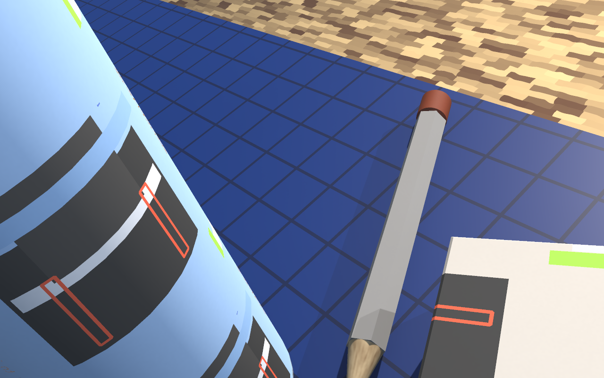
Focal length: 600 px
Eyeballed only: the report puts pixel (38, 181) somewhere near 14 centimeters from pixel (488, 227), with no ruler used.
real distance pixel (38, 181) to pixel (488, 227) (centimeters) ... 13
